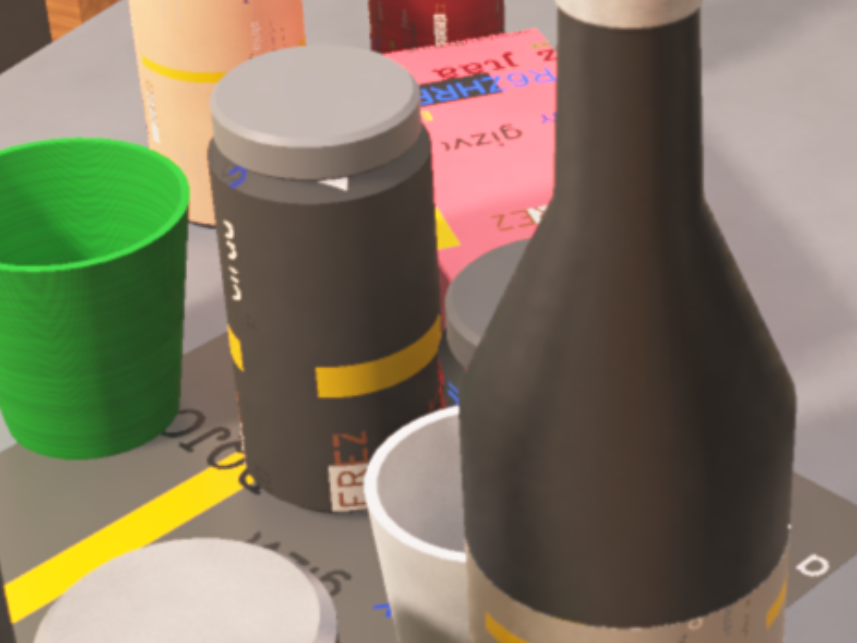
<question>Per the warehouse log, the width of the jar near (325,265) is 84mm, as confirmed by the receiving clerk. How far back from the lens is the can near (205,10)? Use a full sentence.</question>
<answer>Seen from the camera, the can near (205,10) lies at a depth of 1039mm.</answer>
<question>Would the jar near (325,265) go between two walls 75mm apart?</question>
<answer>No</answer>
